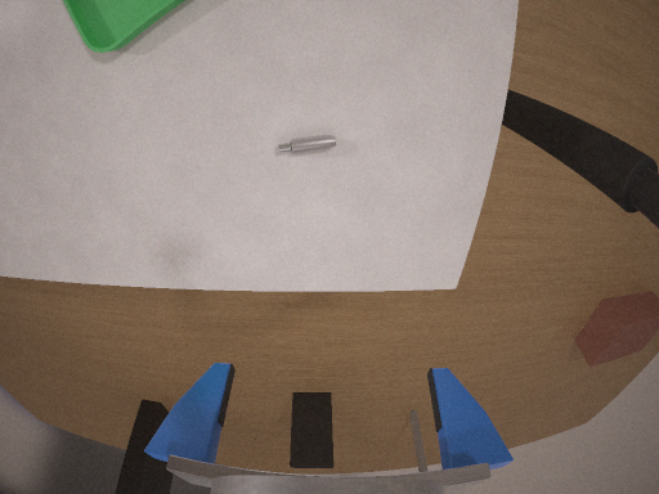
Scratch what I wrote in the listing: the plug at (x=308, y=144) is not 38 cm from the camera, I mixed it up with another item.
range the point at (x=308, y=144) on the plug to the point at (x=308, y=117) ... 2.6 cm
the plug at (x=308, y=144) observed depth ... 28.3 cm
